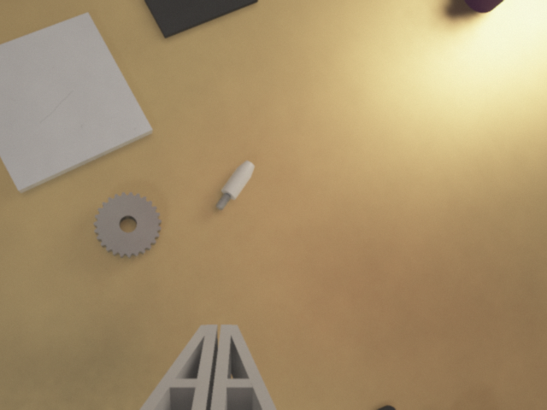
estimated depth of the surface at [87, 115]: 31 centimeters
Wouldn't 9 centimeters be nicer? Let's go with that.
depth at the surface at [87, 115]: 31 centimeters
